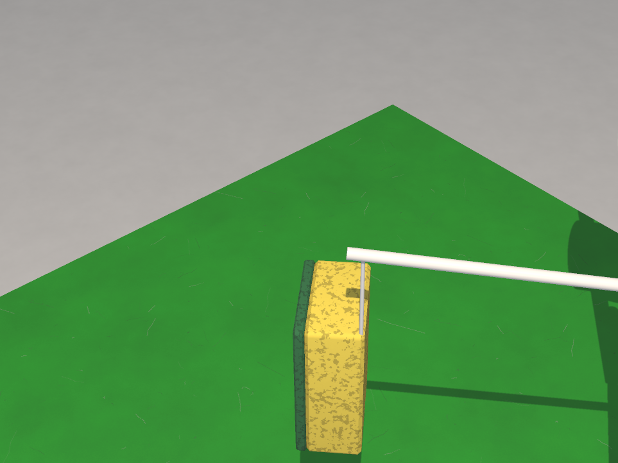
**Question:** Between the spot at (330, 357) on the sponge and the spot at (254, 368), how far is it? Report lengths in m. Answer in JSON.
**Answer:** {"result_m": 0.24}

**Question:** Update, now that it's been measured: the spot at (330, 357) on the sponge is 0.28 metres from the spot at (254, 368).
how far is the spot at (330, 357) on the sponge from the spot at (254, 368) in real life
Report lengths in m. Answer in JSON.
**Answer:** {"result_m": 0.28}

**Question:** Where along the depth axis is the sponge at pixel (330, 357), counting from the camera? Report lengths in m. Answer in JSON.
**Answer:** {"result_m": 0.67}

